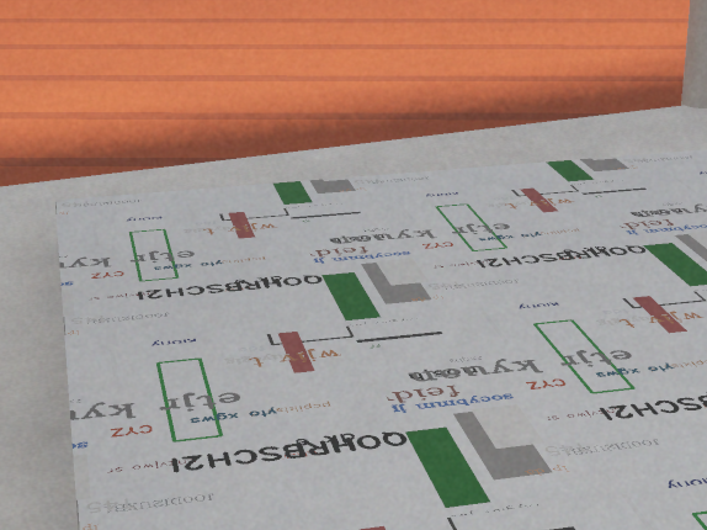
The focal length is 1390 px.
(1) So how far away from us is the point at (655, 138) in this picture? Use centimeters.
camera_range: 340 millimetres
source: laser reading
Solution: 34 centimeters
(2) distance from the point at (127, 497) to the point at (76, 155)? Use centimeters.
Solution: 20.8 centimeters
